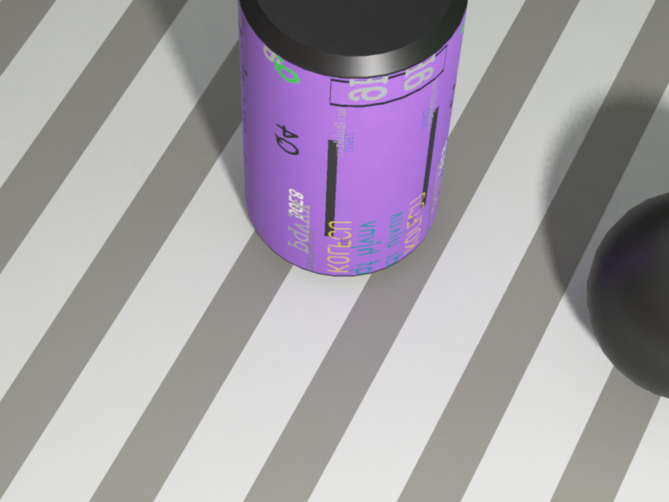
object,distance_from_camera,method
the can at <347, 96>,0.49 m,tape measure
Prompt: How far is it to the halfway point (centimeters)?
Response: 24.5

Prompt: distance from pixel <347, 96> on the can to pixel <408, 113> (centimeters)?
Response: 2.4

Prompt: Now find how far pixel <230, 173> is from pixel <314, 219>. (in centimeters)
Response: 6.3

